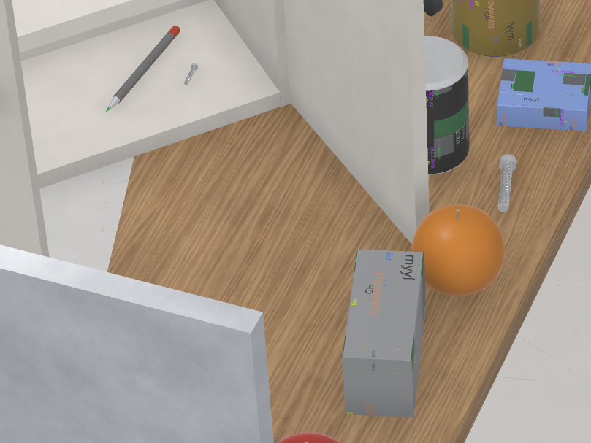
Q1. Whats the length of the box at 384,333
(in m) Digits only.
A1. 0.14

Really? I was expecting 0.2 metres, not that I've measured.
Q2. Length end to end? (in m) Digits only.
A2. 0.14

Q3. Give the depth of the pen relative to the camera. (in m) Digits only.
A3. 2.82

